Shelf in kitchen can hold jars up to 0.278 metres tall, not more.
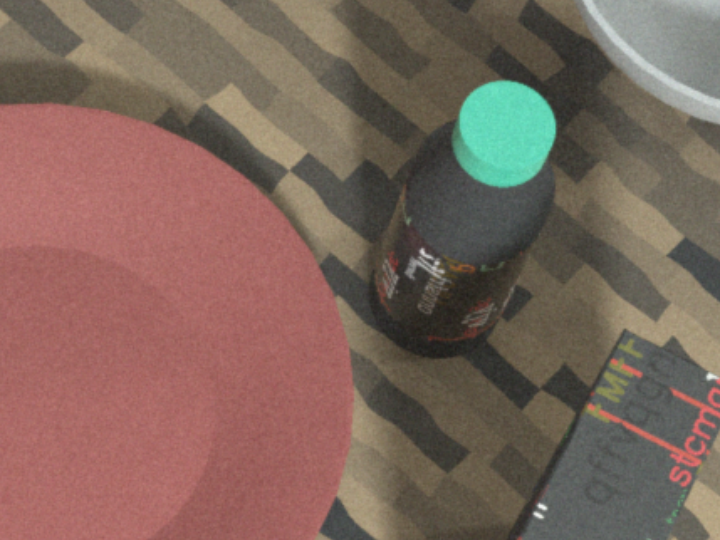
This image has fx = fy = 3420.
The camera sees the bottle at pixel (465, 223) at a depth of 1.076 metres.
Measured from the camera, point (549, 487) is 0.97 metres away.
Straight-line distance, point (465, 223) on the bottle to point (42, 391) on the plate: 0.161 metres.
